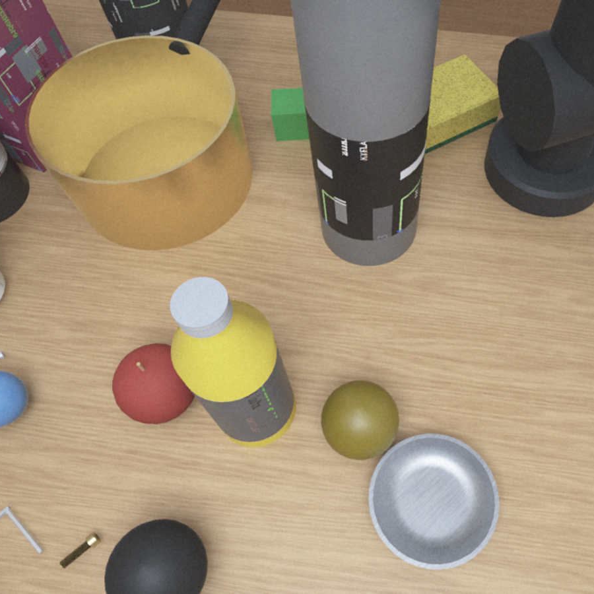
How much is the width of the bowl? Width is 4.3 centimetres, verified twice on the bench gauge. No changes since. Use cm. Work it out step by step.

Physical span = 4.3 cm (from the question)
There's nothing to calculate: the width is 4.3 cm.
